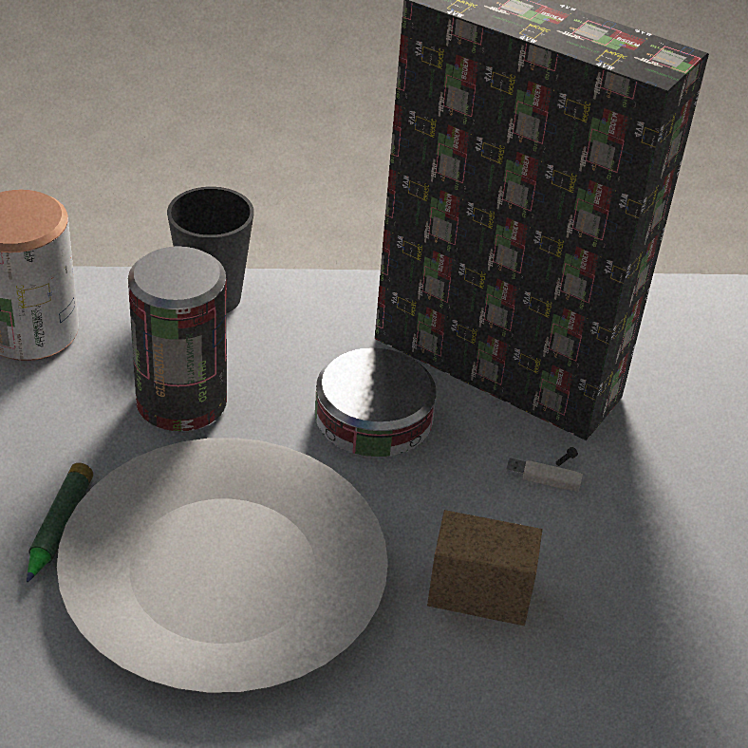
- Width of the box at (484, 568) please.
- About 6.1 centimeters.
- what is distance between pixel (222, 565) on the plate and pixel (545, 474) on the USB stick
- Straight line: 23.4 centimeters.
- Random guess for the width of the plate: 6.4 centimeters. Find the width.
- Probably around 21 centimeters.
